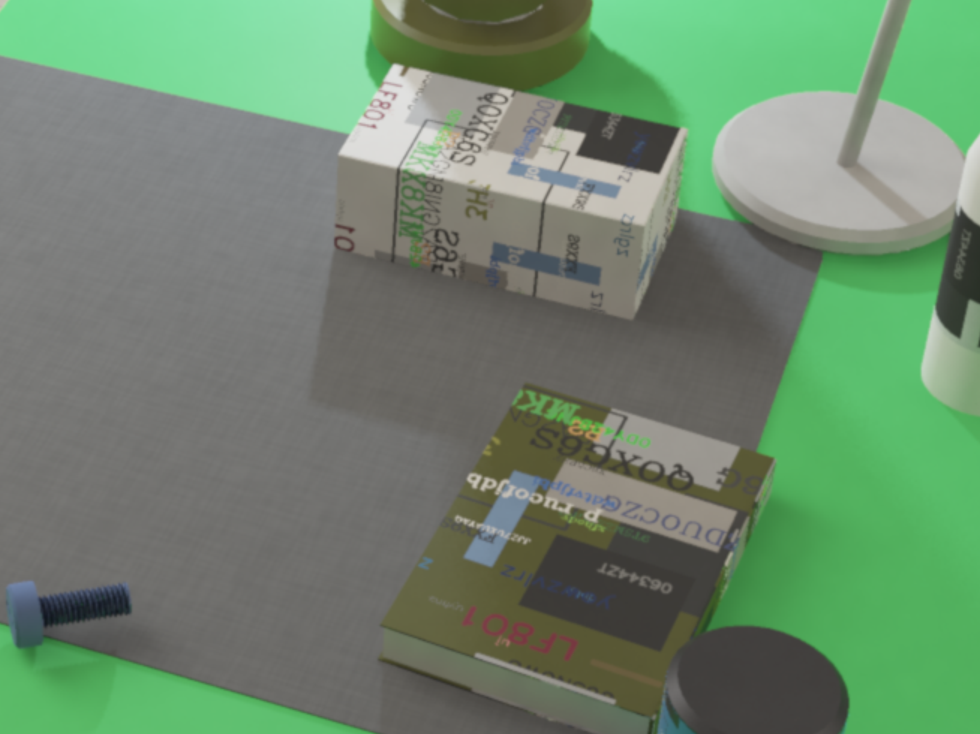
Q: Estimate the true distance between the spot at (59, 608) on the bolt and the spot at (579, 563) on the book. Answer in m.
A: Approximately 0.25 m
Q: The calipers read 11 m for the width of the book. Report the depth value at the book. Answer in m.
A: Approximately 1.3 m
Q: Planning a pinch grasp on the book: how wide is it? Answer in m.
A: I think there's been a mix-up: it looks like 0.13 m, not 11 m.
